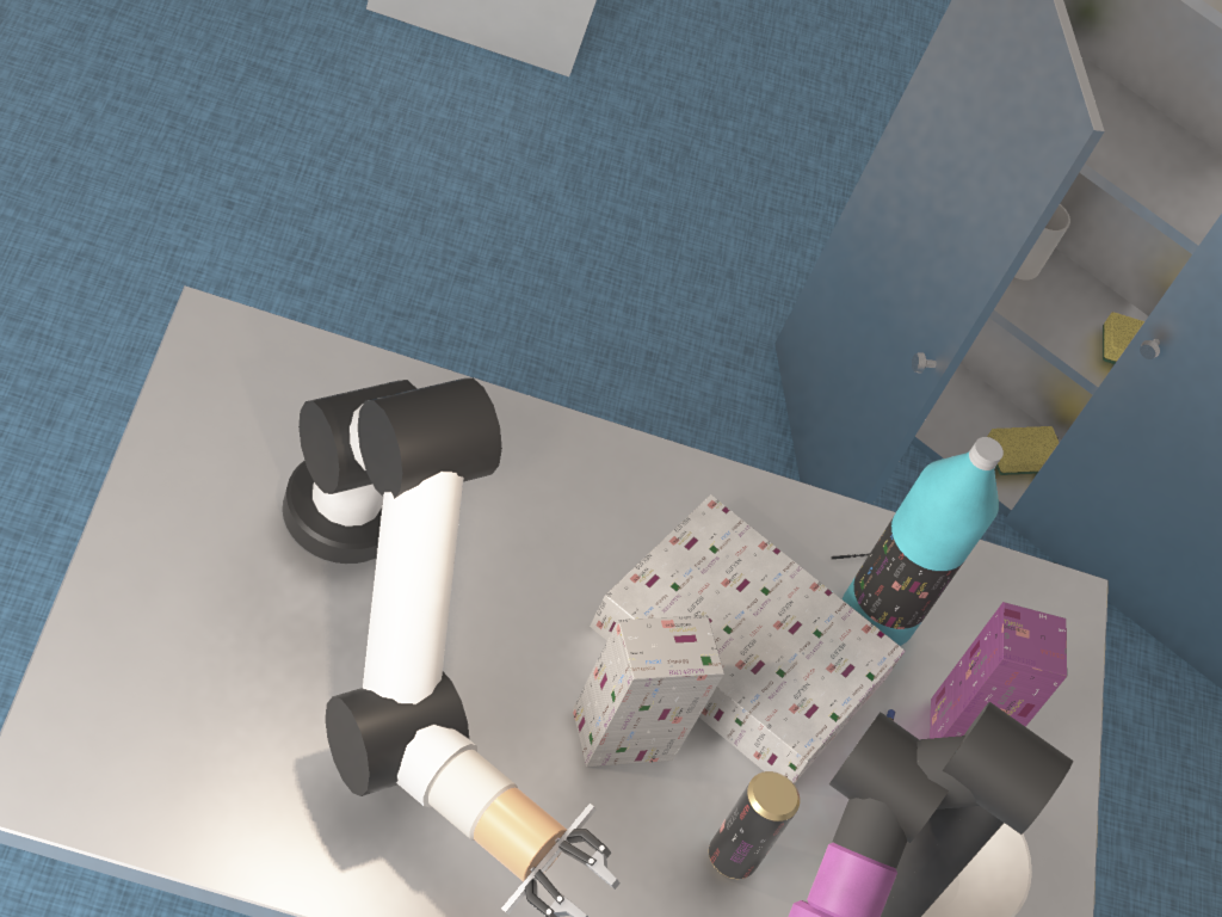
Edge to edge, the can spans 0.05 m.
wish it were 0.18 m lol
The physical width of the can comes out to 0.05 m.
